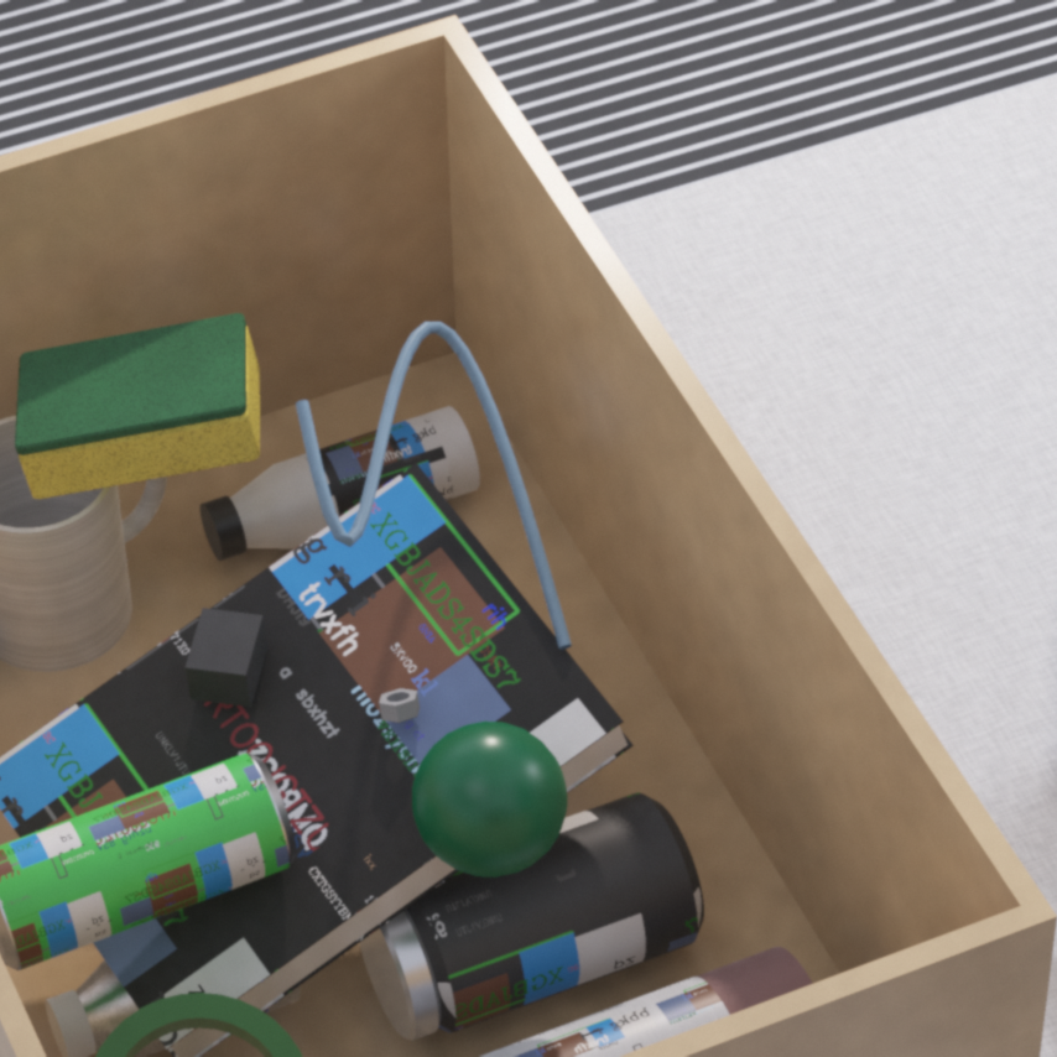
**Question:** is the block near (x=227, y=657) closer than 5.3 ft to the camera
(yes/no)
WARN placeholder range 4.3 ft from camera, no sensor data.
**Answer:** no

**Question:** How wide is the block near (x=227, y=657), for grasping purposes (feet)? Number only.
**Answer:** 0.1

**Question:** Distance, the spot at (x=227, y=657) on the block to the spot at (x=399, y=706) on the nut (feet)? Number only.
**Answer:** 0.3

